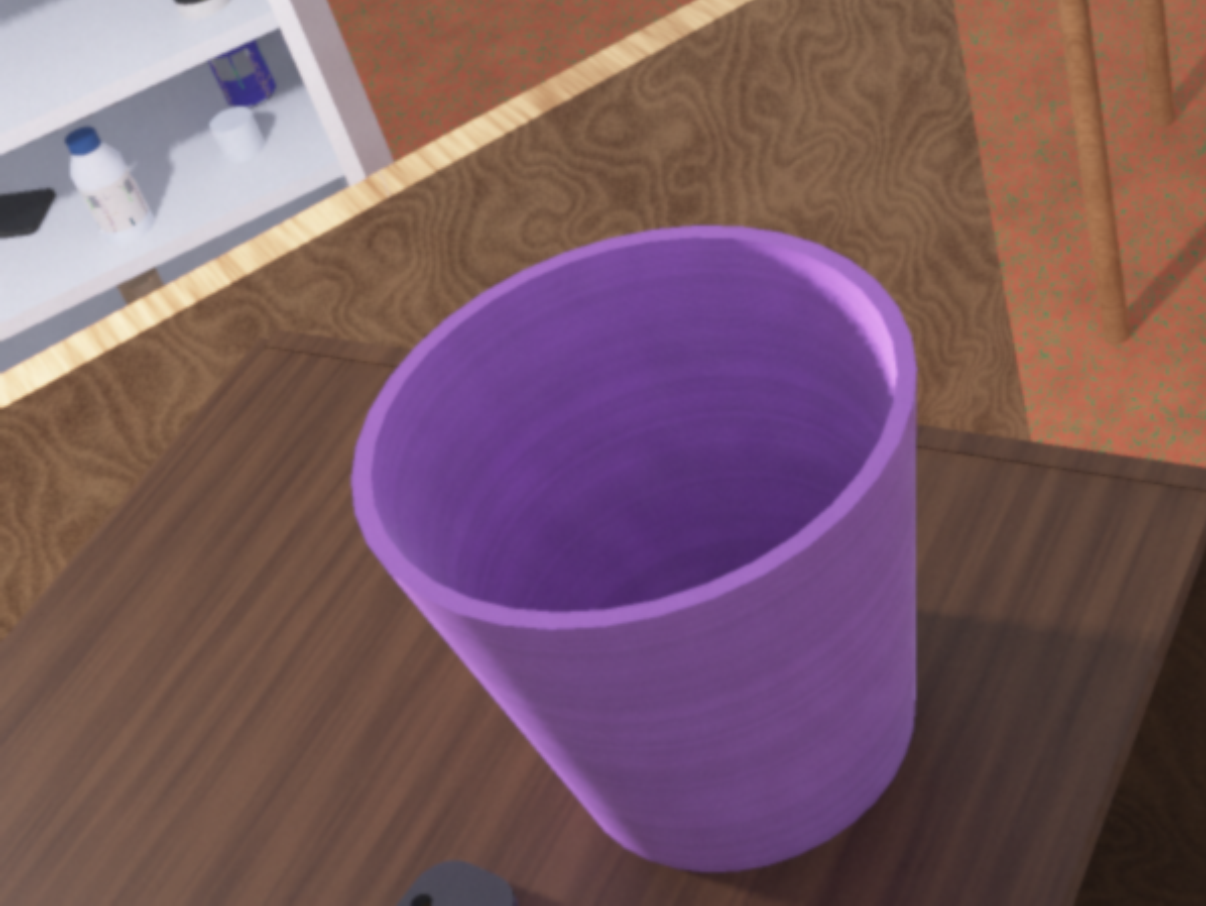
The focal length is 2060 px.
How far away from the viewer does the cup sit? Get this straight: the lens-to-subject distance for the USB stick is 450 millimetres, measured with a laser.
around 367 millimetres
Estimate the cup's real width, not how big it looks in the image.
around 81 millimetres
